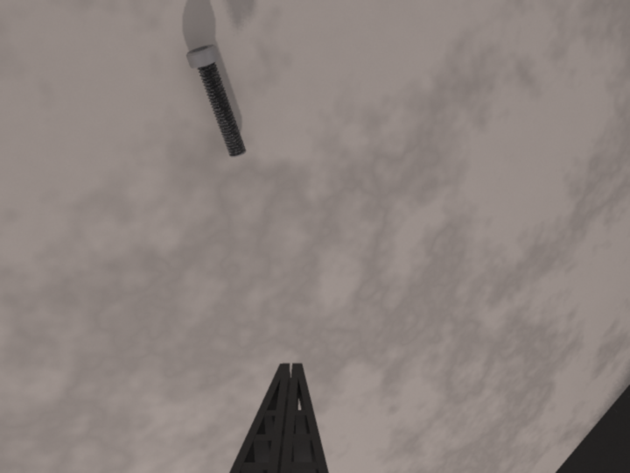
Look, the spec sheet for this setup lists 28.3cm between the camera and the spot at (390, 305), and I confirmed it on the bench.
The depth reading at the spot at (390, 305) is 28.3cm.
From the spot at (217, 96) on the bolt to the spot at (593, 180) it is 26cm.
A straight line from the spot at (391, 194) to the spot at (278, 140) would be 7.1cm long.
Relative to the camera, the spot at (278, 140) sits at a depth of 21.2cm.
